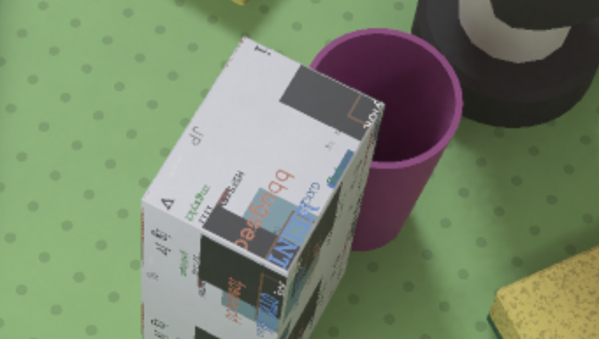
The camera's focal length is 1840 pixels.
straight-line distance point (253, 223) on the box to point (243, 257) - 1.3 cm
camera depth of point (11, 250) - 88.1 cm
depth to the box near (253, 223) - 70.7 cm
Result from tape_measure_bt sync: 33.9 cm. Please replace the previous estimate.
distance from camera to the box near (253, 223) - 33.9 cm
